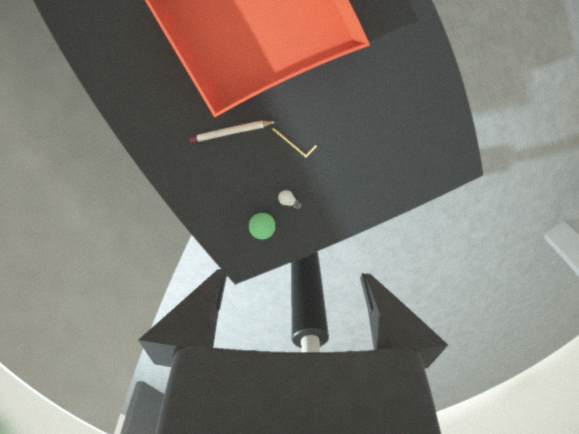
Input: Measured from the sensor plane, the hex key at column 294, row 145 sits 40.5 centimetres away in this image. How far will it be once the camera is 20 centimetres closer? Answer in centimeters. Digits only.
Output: 20.5
